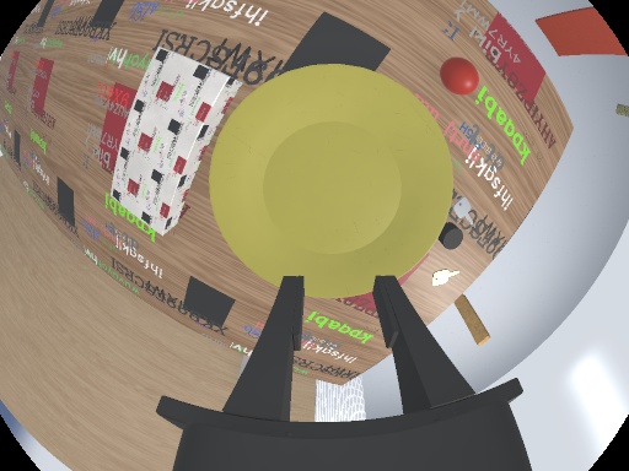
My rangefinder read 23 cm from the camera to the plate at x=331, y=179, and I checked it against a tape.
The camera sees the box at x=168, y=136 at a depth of 17.8 cm.
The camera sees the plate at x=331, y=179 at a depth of 23 cm.
